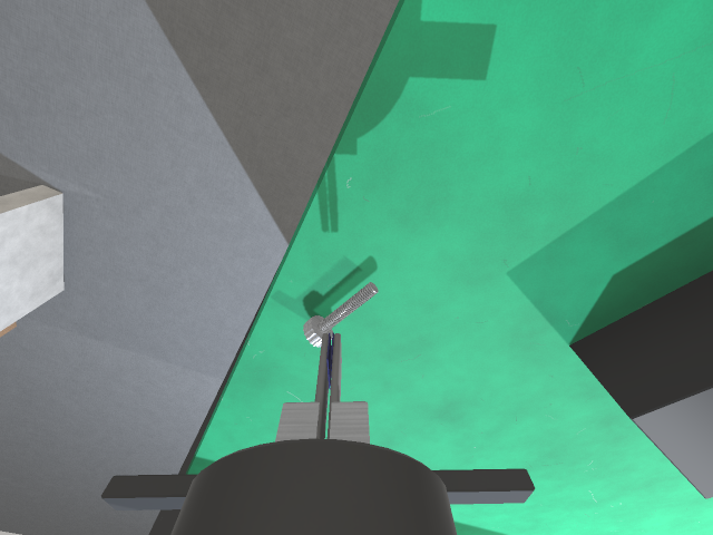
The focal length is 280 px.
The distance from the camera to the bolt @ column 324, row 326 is 17.9 centimeters.
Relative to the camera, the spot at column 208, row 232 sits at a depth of 103.7 centimeters.
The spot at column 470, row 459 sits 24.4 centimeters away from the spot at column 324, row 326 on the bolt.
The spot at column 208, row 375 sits 153.5 centimeters from the camera.
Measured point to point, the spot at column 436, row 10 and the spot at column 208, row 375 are 177.9 centimeters apart.
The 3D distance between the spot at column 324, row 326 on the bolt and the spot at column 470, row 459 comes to 24.4 centimeters.
